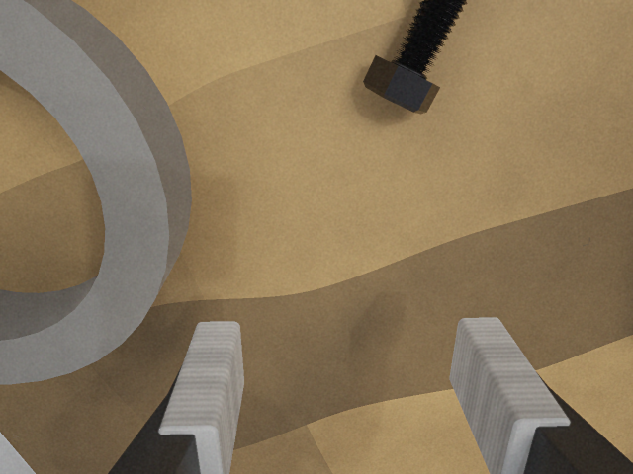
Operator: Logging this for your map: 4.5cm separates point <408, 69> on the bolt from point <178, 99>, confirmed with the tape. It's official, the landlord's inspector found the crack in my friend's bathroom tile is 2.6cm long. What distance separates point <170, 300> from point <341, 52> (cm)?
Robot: The 3D distance between point <170, 300> and point <341, 52> comes to 6.9 cm.
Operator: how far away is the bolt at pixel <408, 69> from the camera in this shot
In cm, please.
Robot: Measured from the camera, the bolt at pixel <408, 69> is 8 cm away.
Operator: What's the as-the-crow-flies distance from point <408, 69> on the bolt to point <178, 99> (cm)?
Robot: The distance from point <408, 69> on the bolt to point <178, 99> is 4.5 cm.
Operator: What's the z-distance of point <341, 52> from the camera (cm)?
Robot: Seen from the camera, point <341, 52> lies at a depth of 8.7 cm.
